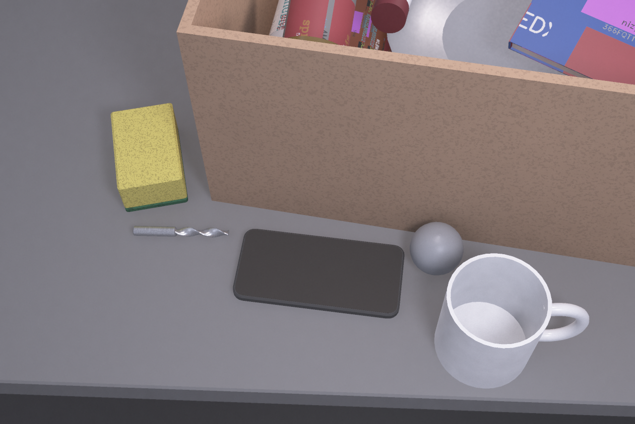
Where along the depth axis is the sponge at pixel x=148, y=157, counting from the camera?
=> Roughly 759 millimetres from the viewpoint.
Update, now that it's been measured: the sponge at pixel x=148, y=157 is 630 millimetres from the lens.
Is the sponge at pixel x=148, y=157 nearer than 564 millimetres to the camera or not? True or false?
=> False.
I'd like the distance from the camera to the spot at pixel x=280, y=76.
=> The camera is 510 millimetres from the spot at pixel x=280, y=76.
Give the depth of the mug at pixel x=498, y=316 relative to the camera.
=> 593 millimetres.
